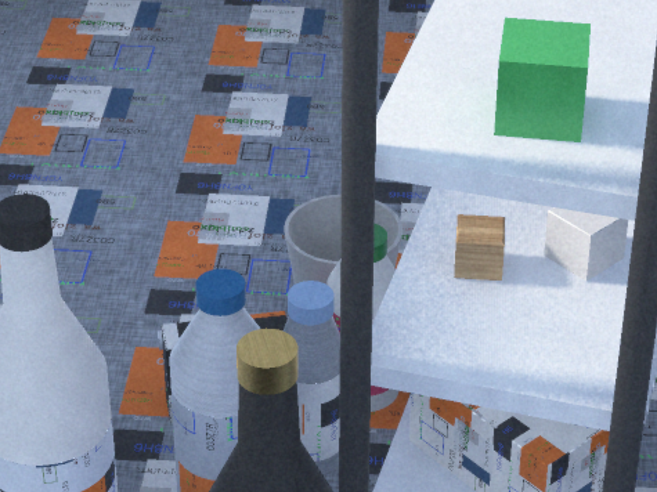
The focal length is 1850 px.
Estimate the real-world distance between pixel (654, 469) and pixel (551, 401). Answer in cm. ~22 cm.
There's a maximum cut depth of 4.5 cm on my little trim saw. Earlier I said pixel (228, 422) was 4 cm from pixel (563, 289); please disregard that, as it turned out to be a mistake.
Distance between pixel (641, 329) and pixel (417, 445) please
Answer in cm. ~28 cm.
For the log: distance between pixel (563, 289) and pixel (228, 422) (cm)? ~22 cm.
